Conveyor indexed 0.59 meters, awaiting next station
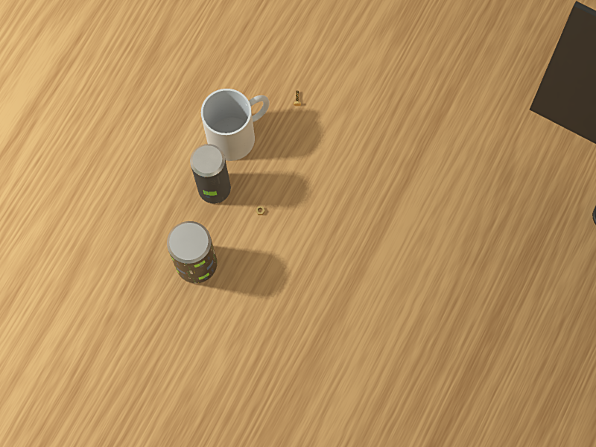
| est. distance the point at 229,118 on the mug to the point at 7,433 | 0.61 meters |
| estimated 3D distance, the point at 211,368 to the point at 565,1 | 0.86 meters |
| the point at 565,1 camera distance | 2.02 meters |
